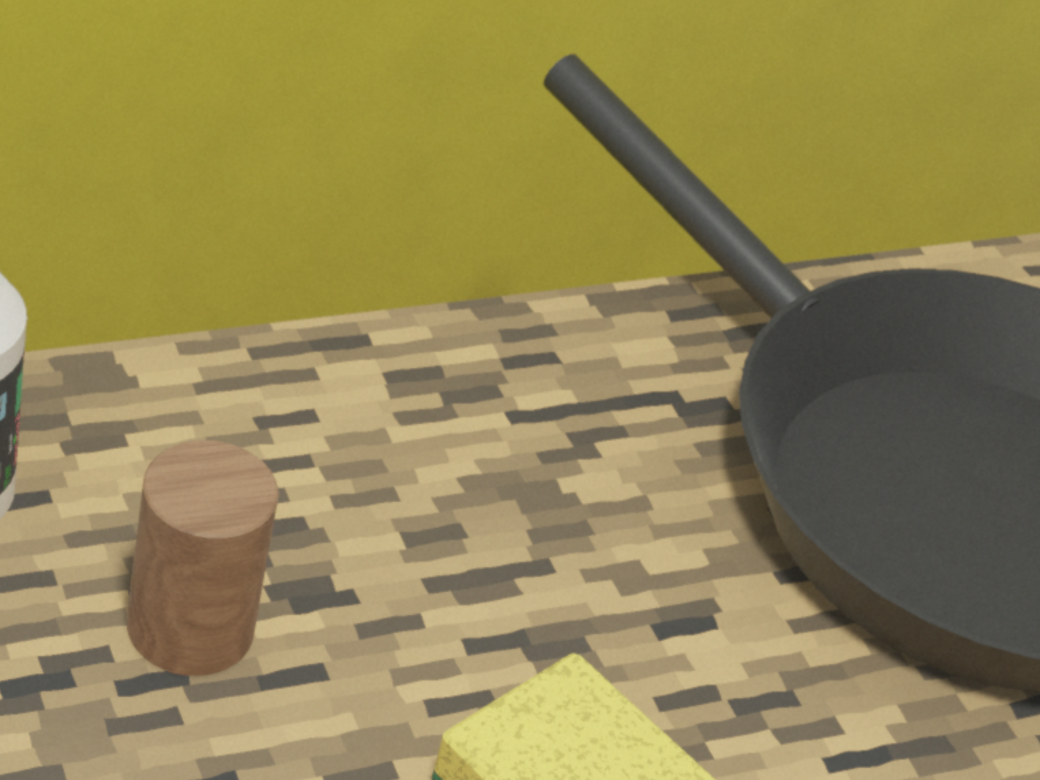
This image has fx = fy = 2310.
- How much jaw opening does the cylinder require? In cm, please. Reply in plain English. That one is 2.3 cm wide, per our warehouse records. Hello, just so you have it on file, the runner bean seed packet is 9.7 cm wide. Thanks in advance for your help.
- 2.3 cm wide.
